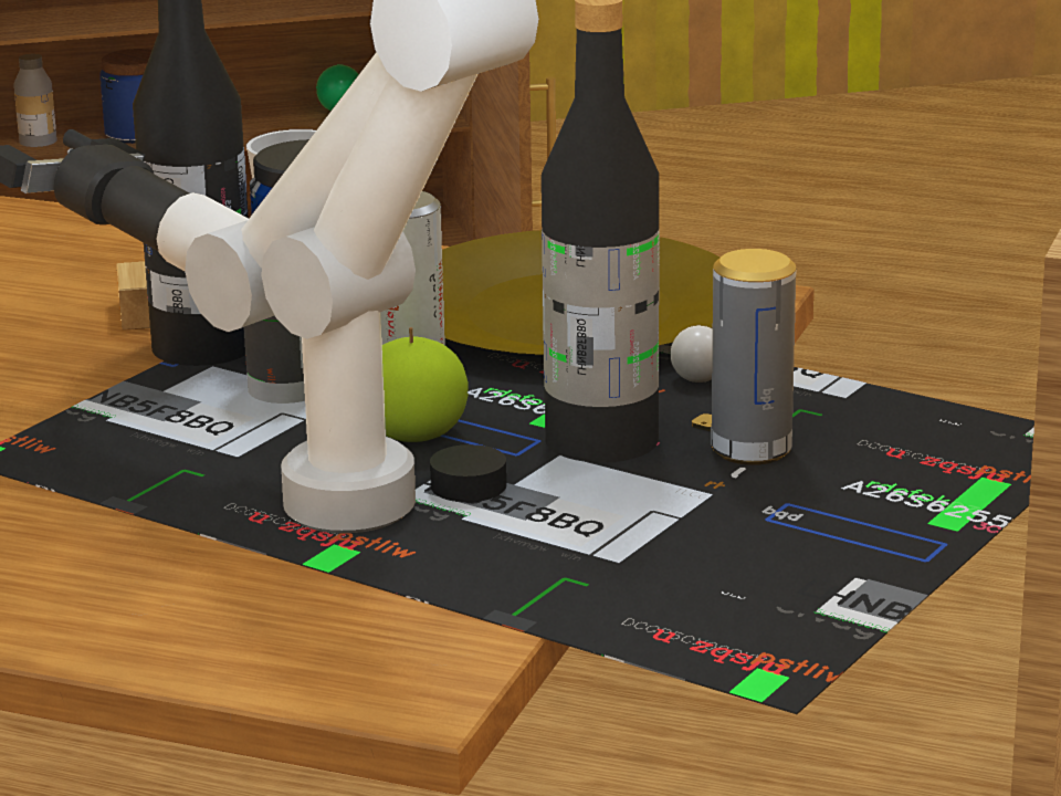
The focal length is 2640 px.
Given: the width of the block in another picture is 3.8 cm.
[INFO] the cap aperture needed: 5 cm
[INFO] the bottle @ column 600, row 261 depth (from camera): 168 cm
